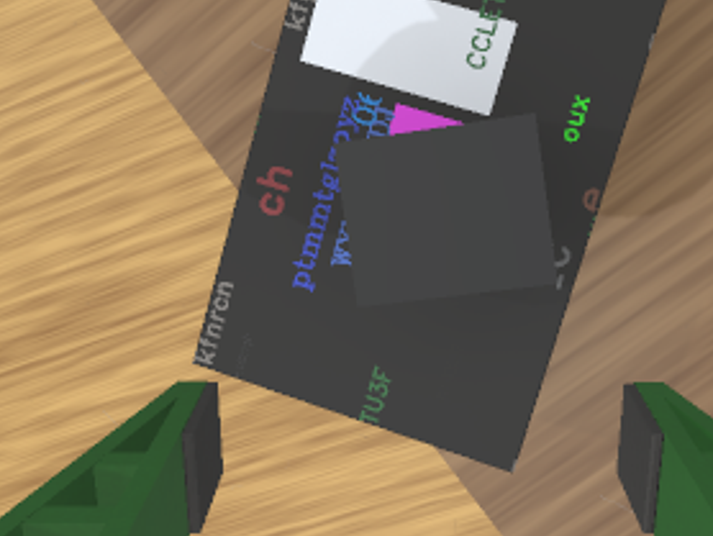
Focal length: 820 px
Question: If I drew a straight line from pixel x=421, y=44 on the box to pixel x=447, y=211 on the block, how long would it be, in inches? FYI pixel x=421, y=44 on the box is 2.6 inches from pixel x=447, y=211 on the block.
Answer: 2.6 inches

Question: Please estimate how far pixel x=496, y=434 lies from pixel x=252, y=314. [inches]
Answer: 3.2 inches

